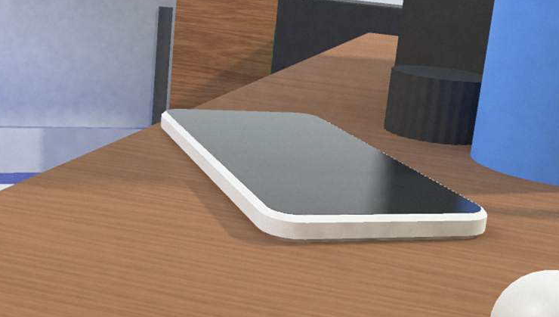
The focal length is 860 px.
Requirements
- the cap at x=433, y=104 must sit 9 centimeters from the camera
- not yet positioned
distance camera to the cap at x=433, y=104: 40 centimeters
